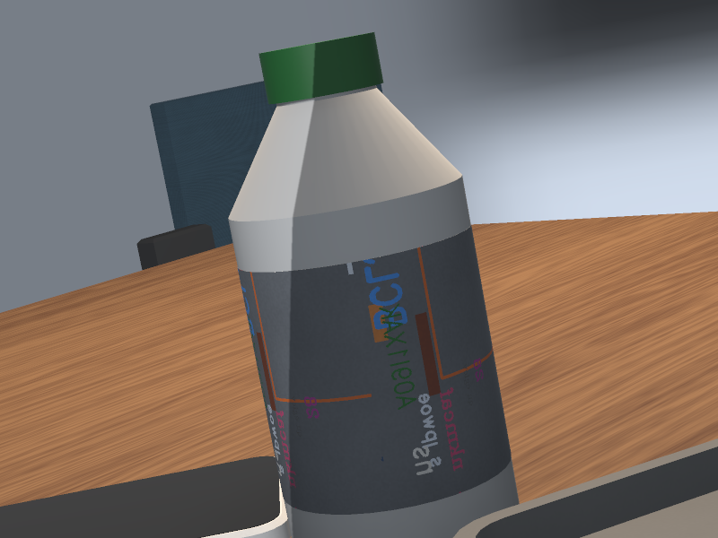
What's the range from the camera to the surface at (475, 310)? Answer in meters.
0.387

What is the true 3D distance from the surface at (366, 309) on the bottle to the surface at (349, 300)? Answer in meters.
0.005

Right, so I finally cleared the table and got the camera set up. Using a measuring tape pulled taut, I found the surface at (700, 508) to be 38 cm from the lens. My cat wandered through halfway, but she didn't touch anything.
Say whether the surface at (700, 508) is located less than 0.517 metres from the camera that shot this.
yes

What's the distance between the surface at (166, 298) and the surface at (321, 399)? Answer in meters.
0.535

